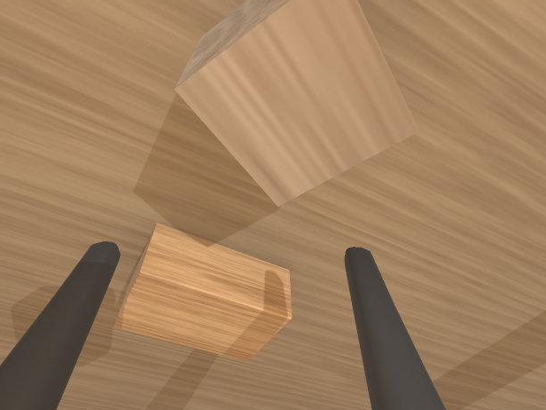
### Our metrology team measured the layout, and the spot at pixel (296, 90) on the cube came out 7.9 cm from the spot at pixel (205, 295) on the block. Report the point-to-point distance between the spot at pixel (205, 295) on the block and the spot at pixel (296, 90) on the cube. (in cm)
The stated value is 7.9 cm.

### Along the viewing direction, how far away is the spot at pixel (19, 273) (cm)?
The camera is 14.6 cm from the spot at pixel (19, 273).

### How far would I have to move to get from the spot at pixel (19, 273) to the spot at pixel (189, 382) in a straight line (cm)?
11.2 cm

